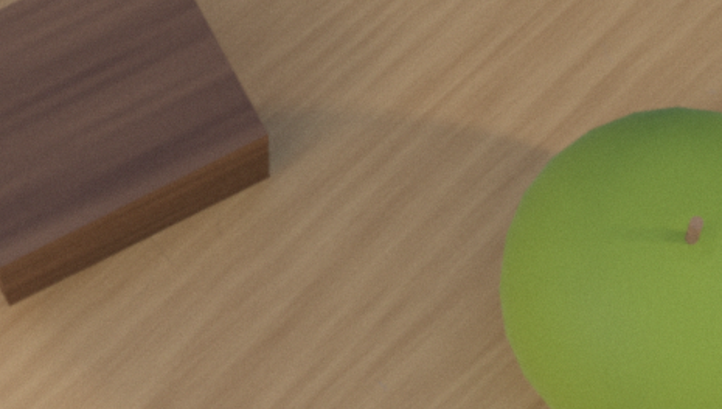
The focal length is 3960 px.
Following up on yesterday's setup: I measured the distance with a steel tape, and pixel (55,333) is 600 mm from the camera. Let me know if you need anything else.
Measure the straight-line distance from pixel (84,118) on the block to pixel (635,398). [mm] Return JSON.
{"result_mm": 93}
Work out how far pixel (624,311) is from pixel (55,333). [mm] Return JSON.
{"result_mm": 94}
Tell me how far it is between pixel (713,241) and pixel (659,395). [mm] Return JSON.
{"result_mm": 23}
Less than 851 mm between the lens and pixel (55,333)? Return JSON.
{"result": true}
